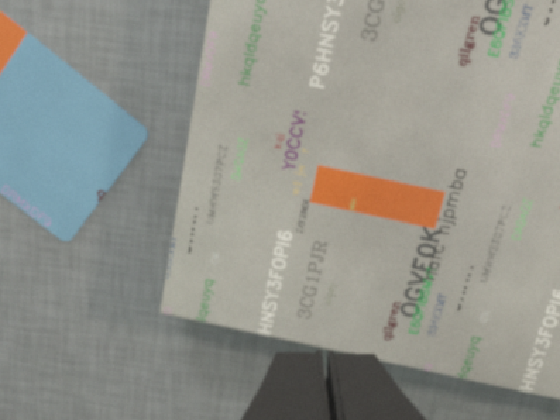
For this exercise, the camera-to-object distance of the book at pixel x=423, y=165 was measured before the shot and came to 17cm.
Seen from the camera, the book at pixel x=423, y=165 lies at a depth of 17cm.
